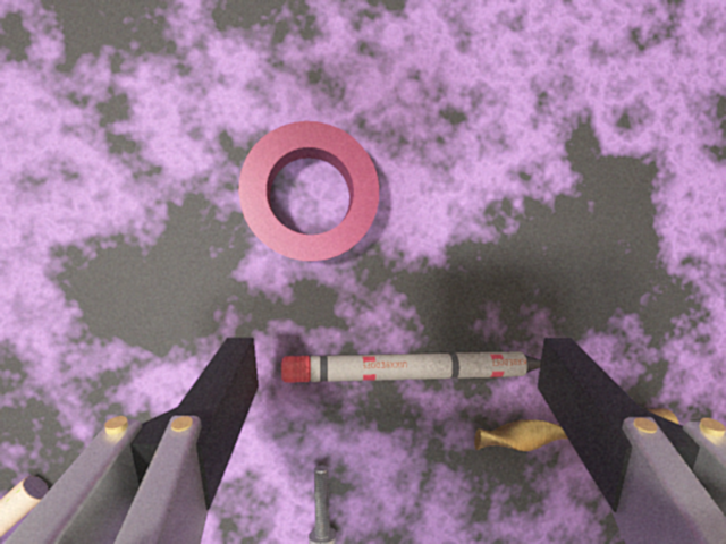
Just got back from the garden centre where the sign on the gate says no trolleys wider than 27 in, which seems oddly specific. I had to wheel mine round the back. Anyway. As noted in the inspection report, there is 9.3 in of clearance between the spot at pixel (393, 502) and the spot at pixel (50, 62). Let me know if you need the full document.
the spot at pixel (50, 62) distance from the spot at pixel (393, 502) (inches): 9.3
